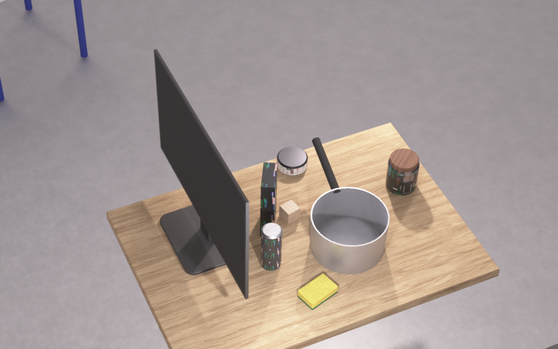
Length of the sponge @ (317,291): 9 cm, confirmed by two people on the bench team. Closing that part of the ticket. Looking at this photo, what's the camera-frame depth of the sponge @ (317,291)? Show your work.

Actual size = 9.0 cm (your figure)
Edge pixels: (303, 301), (332, 281)
Apparent size = sqrt((332 - 303)^2 + (301 - 281)^2) = 35 px
Focal length: about 1190 px
Depth = focal length * actual size / apparent size = 1190 * 9.0 / 35 = 306.0 cm
